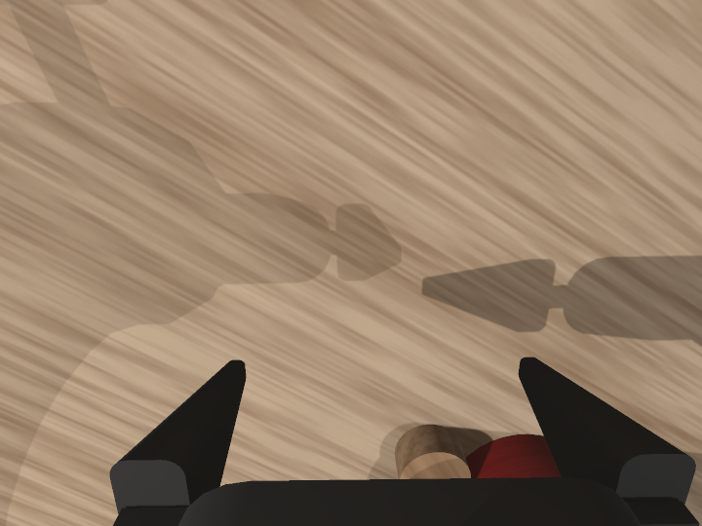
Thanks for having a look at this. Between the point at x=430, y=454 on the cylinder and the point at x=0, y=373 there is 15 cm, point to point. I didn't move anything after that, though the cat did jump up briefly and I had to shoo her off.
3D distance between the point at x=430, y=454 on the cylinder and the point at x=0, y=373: 15 cm
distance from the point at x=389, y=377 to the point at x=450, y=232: 6 cm
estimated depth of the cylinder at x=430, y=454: 17 cm
